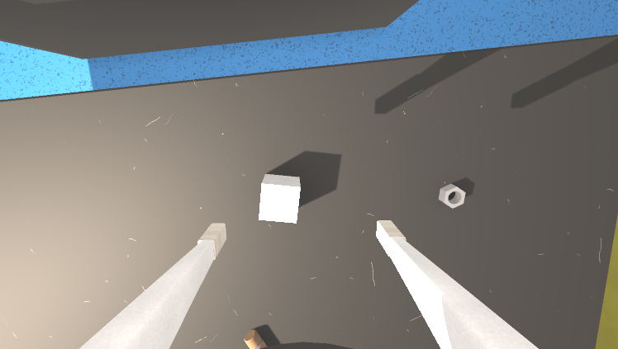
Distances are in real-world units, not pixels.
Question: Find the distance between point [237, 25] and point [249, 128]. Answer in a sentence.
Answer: Measured in 3D, the distance from point [237, 25] to point [249, 128] is 561 millimetres.

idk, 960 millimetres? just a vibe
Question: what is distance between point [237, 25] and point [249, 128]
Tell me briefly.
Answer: The Euclidean distance from point [237, 25] to point [249, 128] measures 561 millimetres.

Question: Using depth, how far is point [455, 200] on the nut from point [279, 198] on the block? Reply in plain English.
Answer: Straight-line distance, point [455, 200] on the nut to point [279, 198] on the block: 174 millimetres.

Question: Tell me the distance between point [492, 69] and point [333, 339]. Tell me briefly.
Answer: As the crow flies, point [492, 69] to point [333, 339] is 319 millimetres.

